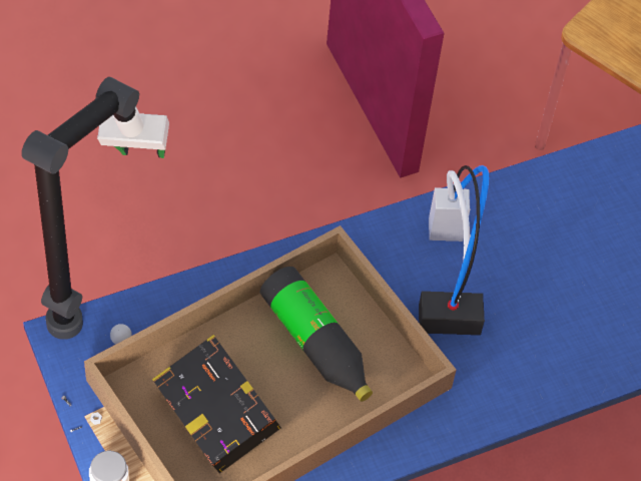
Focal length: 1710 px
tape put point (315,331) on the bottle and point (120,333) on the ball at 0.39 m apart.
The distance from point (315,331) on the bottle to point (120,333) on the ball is 0.39 m.
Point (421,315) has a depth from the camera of 3.48 m.
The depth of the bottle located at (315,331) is 3.39 m.
